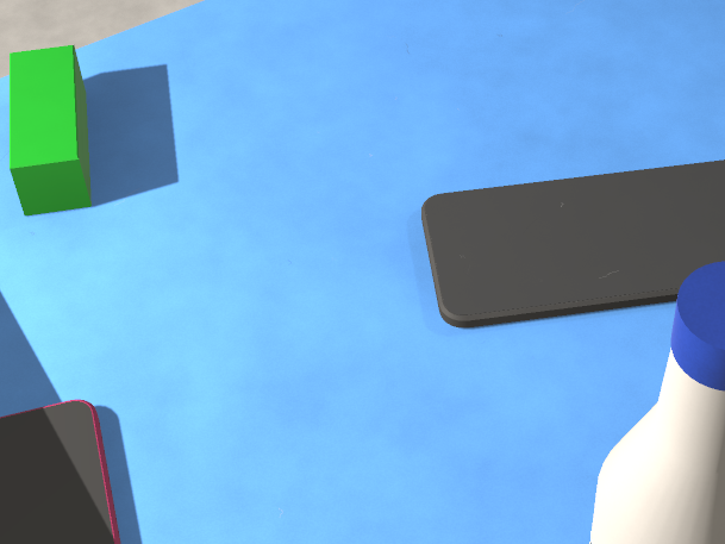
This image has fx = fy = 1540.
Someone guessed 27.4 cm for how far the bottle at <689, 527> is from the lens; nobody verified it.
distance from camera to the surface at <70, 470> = 63.7 cm
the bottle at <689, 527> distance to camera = 43.3 cm
